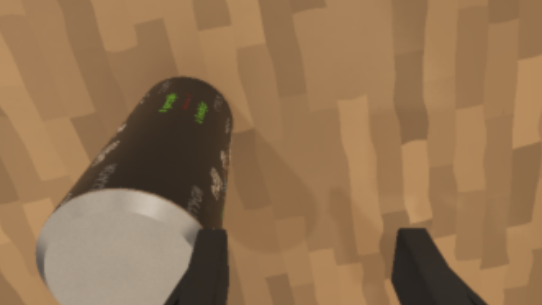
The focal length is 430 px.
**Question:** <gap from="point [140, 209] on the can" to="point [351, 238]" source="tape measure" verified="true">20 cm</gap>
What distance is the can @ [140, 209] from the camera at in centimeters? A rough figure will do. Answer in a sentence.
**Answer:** It's 12 cm away.

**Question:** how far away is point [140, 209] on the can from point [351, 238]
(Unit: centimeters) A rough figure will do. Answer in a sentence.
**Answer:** It comes to 20 cm.

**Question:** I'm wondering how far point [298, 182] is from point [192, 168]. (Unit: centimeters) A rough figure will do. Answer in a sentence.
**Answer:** I get 13 cm.

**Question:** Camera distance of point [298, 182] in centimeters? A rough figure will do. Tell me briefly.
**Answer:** 27 cm from the camera.

